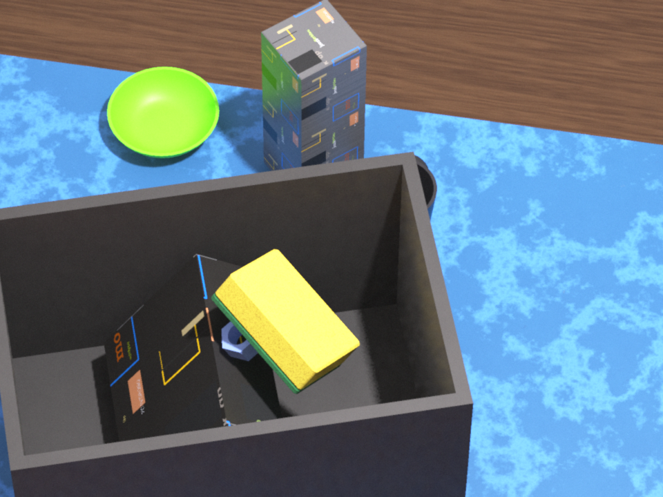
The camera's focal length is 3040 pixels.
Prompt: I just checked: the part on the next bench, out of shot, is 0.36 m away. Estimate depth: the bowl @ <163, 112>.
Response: 2.9 m

